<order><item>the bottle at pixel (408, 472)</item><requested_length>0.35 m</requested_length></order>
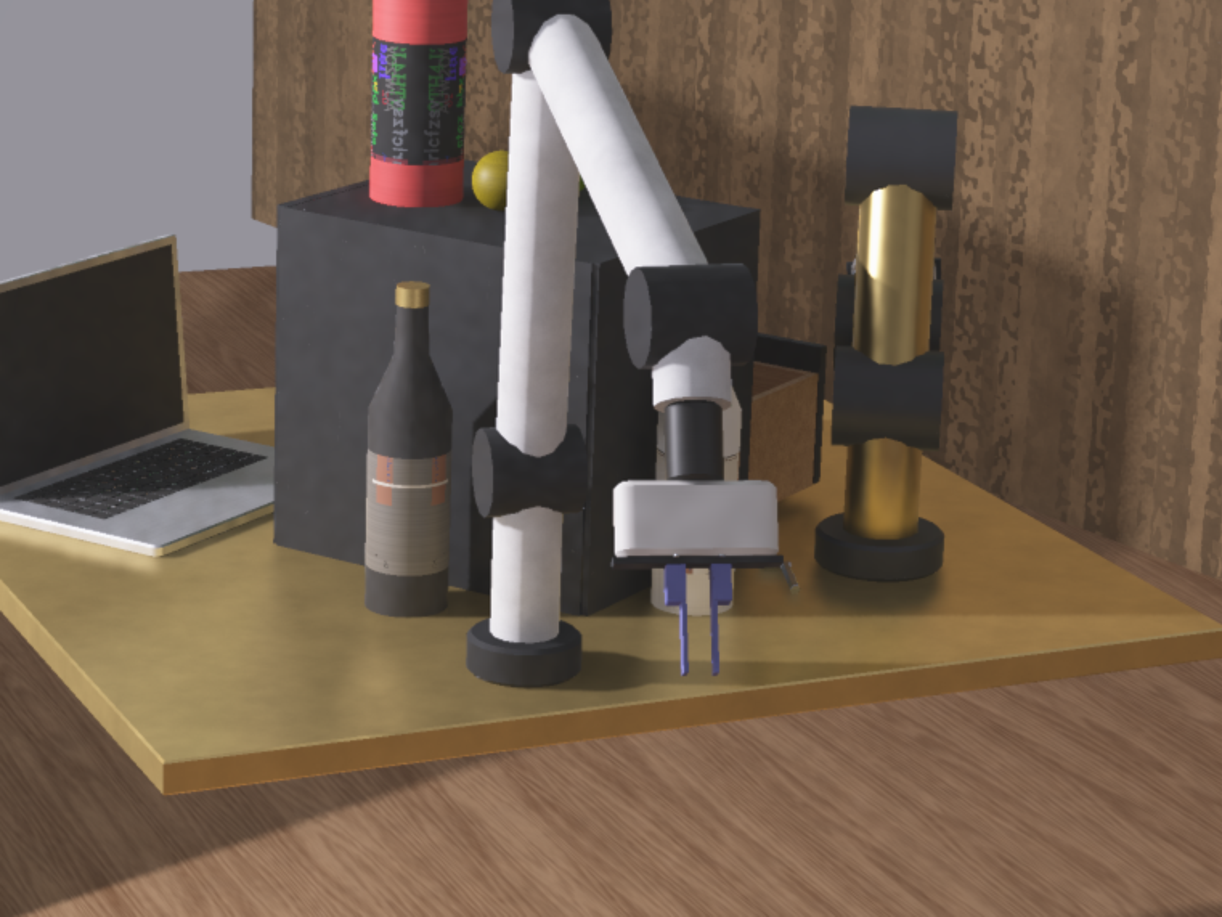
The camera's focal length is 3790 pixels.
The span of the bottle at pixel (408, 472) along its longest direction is 0.31 m.
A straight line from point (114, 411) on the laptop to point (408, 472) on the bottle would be 0.56 m long.
